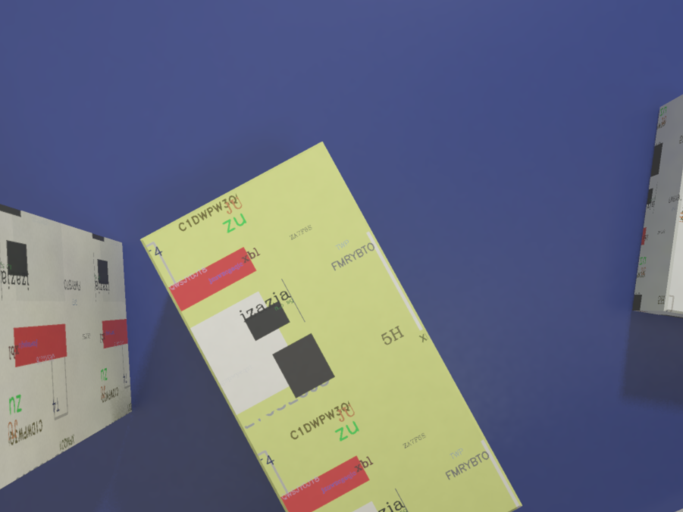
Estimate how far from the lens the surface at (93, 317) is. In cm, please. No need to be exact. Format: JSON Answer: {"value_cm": 27}
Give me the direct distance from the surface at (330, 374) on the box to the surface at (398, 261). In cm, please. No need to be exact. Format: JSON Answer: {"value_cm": 9}
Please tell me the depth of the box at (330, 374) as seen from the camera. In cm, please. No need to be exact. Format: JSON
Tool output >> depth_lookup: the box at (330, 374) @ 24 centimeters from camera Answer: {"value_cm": 24}
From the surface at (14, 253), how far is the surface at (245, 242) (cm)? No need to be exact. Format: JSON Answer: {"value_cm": 7}
